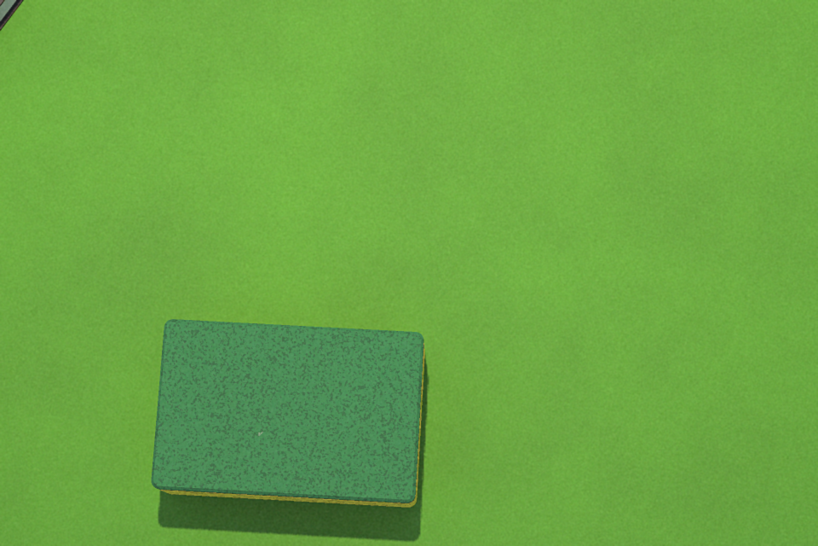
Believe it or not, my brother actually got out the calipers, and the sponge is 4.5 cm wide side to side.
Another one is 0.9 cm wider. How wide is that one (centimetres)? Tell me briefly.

That would be 5.4 cm.

